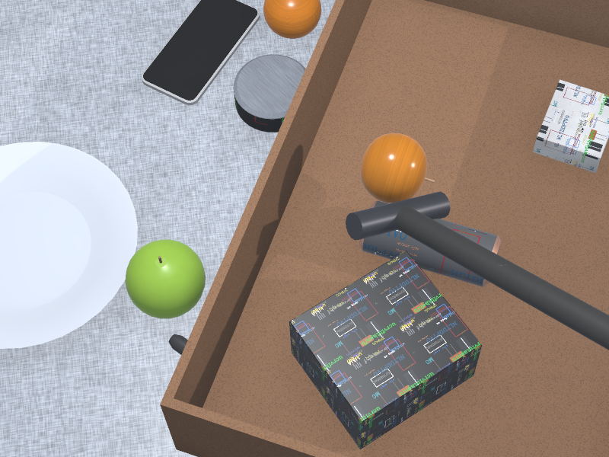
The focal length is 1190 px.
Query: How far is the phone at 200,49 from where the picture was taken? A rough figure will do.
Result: 134 centimeters from the camera.
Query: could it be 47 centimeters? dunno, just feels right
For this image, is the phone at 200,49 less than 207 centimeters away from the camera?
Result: yes
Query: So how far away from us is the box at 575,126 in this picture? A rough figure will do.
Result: Estimated at 125 centimeters.
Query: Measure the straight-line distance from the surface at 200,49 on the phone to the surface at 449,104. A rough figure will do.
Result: Around 29 centimeters, point to point.
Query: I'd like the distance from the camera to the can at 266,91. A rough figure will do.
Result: I'd estimate 128 centimeters.
